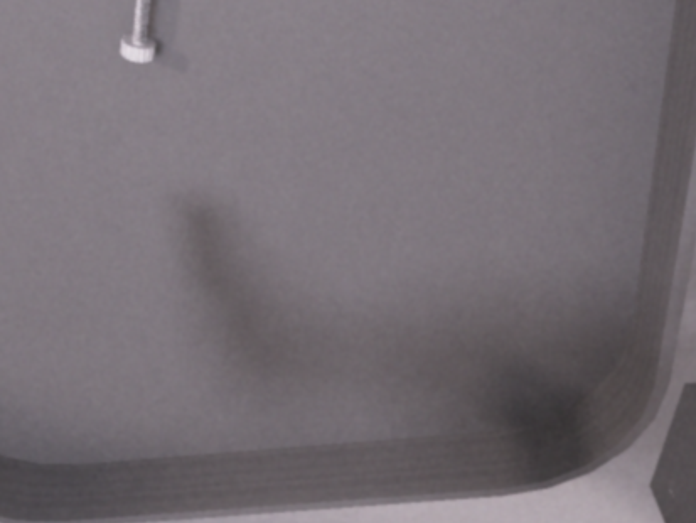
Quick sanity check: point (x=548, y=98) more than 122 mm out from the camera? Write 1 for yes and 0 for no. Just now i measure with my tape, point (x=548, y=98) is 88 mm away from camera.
0
